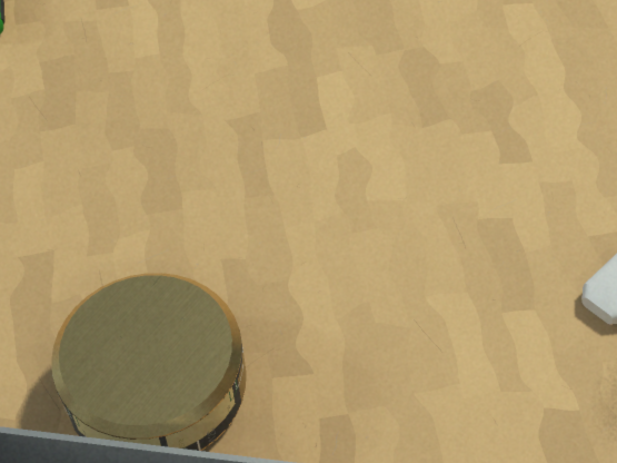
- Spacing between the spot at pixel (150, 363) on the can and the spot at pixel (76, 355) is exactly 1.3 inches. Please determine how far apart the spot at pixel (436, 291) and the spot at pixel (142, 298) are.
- I get 5.5 inches.
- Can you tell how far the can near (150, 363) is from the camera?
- 20.9 inches.
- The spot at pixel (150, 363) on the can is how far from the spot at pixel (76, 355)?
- According to the information above, 1.3 inches.
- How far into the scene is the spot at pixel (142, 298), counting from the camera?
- The depth is 21.7 inches.
